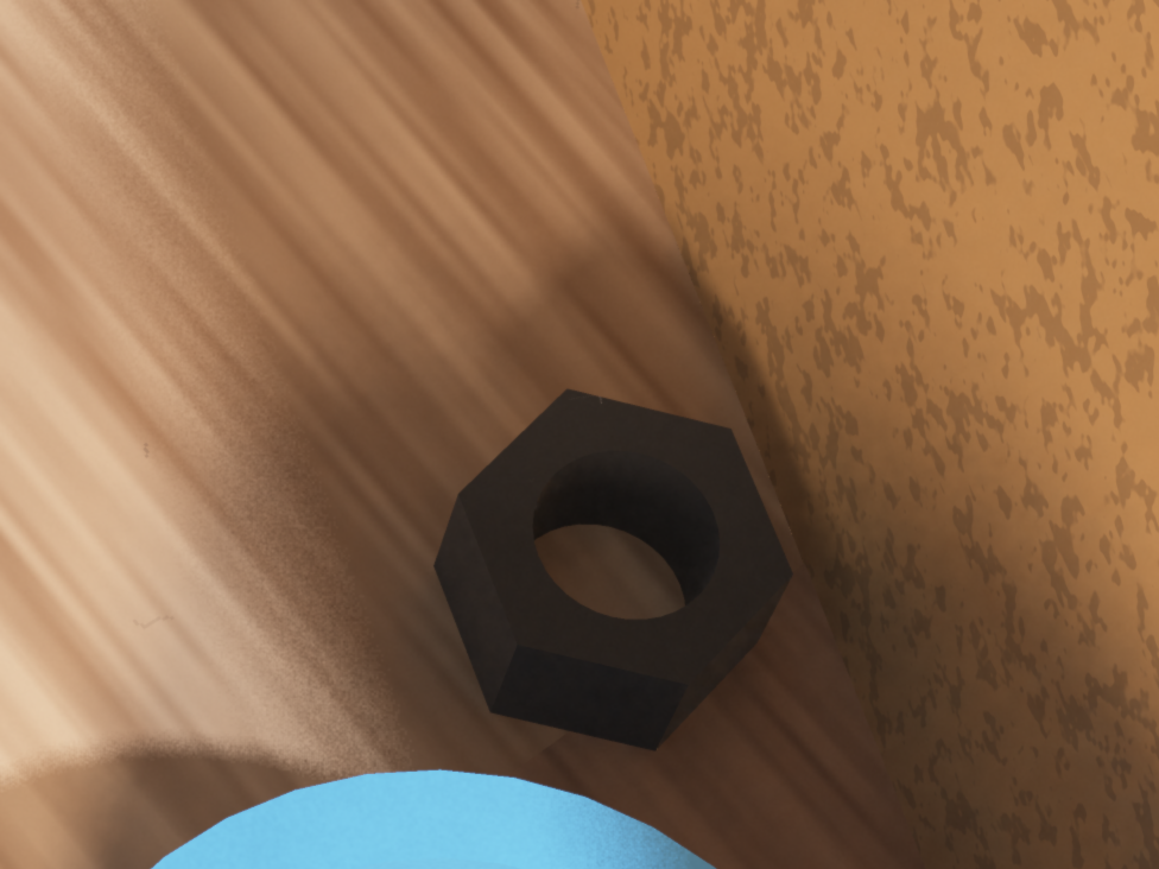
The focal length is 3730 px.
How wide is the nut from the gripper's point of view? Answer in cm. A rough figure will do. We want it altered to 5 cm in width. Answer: 4
